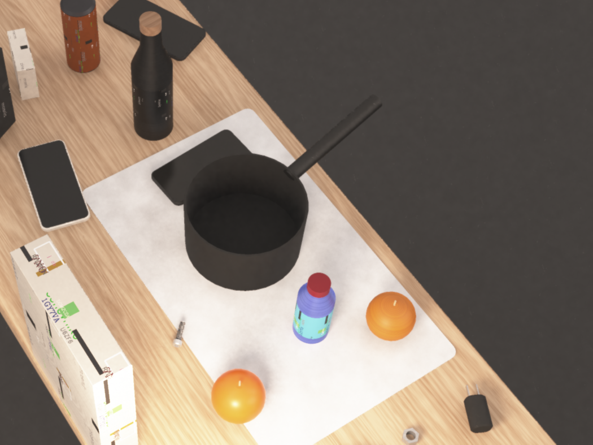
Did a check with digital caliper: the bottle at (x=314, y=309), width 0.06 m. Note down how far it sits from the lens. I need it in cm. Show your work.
Actual size = 6.0 cm, as given
Edge pixels: (296, 304), (332, 311)
Size in the image = sqrt((332 - 296)^2 + (311 - 304)^2) = 37 px
Focal length: about 1170 px
Distance = focal length * actual size / size in the image = 1170 * 6.0 / 37 = 189.7 cm
